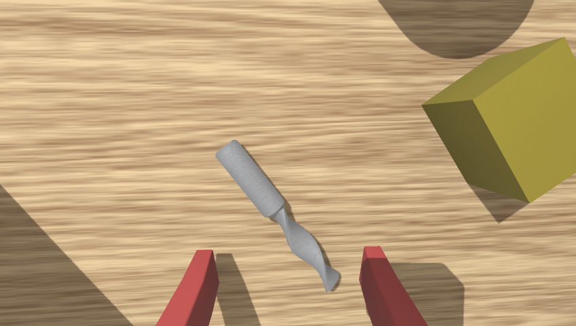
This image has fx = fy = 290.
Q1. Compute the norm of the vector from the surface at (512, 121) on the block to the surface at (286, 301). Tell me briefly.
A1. Roughly 12.7 cm in a straight line.

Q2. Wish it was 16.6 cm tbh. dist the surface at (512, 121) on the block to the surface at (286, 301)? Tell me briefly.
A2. Approximately 12.7 cm.

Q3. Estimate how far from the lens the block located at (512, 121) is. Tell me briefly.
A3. It's roughly 10.5 cm from the lens.

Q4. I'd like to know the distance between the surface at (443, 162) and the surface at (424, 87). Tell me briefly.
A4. 3.8 cm or so.

